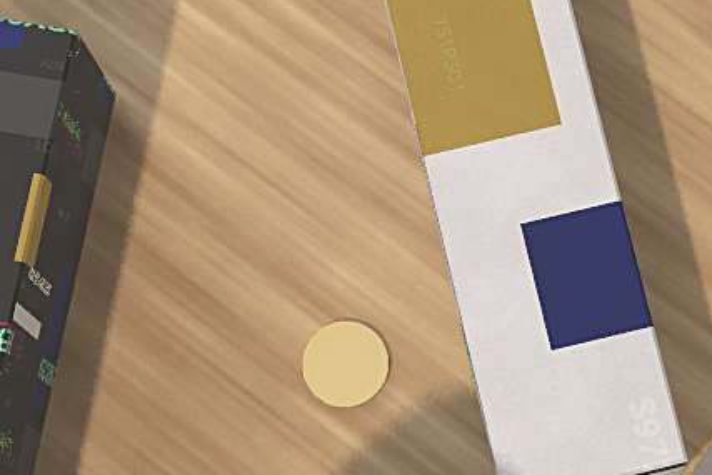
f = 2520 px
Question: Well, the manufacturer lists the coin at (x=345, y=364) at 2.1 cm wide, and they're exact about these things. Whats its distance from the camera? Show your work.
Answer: Physical span ~ 2.1 cm (as stated)
Opposite edges: (302, 364), (387, 364)
Apparent span = 387 - 302 = 85 px
Distance from the camera = focal length * physical span / apparent span = 2520 * 2.1 / 85 = 62.3 cm
